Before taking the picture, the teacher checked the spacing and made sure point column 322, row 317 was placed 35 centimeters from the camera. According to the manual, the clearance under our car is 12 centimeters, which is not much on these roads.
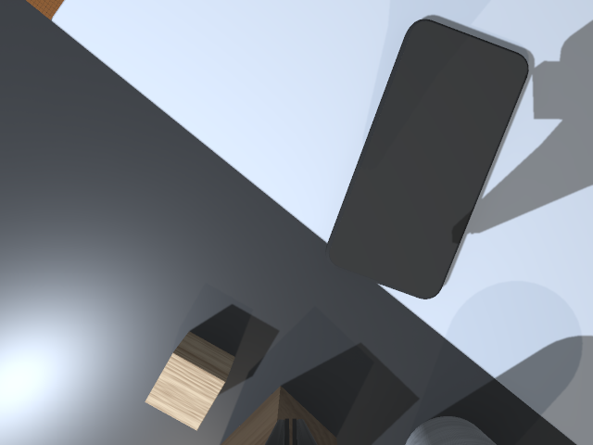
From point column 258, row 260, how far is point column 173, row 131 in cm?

12.6 centimeters

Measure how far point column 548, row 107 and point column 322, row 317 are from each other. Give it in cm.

25 centimeters

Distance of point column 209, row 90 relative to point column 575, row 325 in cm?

36.1 centimeters

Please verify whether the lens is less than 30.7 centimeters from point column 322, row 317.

No

